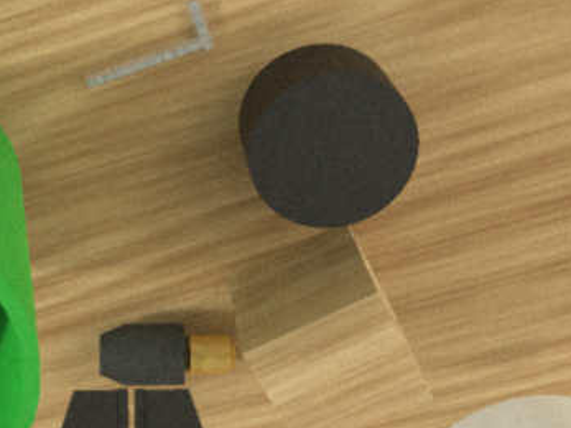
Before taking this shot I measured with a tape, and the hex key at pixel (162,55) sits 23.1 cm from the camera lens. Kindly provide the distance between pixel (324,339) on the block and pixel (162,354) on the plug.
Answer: 4.7 cm
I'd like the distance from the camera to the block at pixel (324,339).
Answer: 23.7 cm
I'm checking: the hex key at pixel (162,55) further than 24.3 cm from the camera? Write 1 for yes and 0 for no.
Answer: 0
